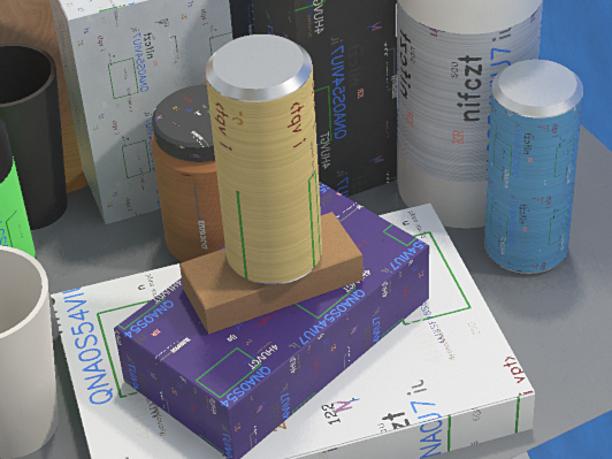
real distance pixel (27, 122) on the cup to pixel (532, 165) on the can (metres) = 0.31
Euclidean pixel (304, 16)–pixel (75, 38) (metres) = 0.14
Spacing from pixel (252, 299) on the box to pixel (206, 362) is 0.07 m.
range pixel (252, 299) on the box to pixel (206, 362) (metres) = 0.07
